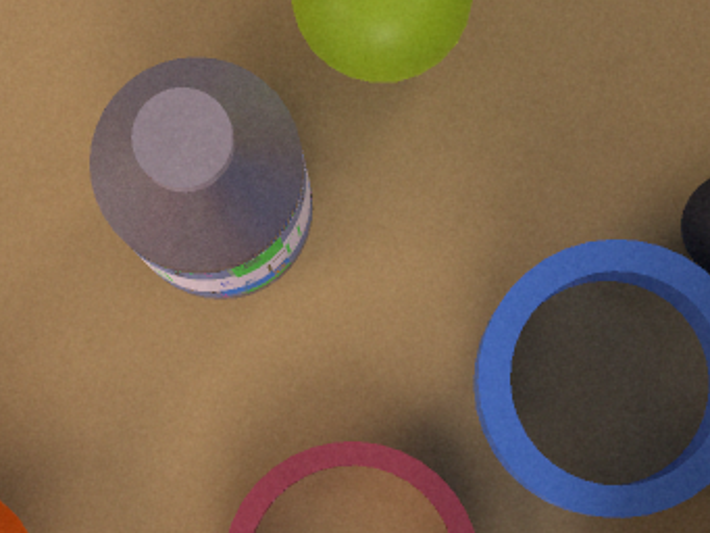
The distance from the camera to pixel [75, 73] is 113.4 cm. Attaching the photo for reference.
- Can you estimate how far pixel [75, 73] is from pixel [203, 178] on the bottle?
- ~24.8 cm
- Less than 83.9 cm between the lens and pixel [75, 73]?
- no
